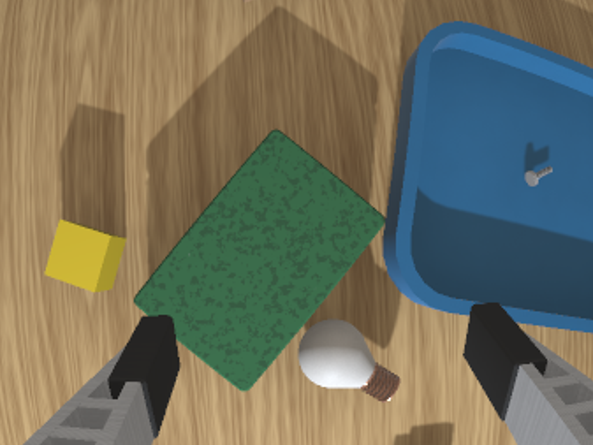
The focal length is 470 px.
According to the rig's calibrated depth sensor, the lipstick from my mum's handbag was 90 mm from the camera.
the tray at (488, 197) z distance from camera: 261 mm.
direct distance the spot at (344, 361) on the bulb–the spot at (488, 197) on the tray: 130 mm.
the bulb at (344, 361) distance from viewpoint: 213 mm.
